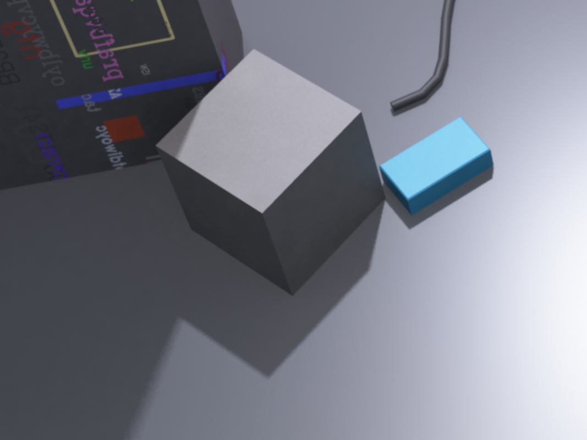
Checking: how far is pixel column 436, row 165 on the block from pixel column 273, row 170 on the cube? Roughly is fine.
About 0.07 metres
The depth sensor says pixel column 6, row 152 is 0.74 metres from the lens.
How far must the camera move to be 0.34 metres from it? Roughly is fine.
0.4 metres
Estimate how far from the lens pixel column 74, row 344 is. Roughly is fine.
About 0.71 metres
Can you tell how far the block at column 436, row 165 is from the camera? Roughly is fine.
About 0.71 metres
